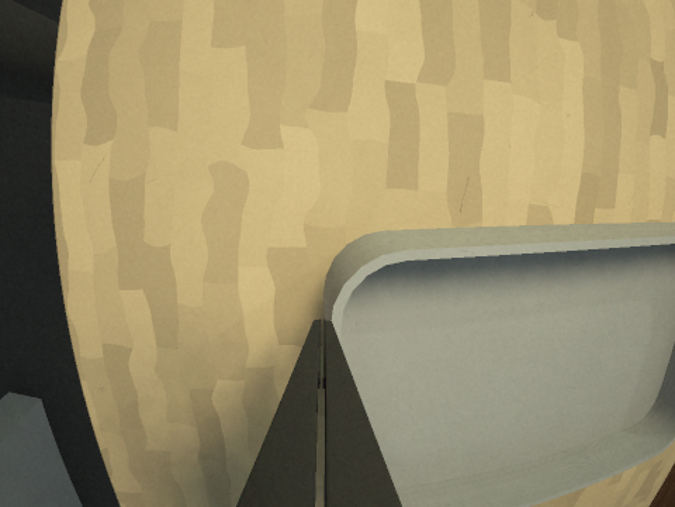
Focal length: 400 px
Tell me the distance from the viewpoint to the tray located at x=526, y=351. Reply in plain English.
Seen from the camera, the tray located at x=526, y=351 lies at a depth of 20.6 cm.
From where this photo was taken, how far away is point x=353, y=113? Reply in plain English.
The range from the camera to point x=353, y=113 is 17 cm.
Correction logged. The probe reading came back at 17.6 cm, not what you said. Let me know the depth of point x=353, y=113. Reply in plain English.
The depth of point x=353, y=113 is 17.6 cm.
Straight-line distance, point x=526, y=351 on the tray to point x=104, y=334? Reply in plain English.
Going straight from point x=526, y=351 on the tray to point x=104, y=334 covers 24.1 cm.
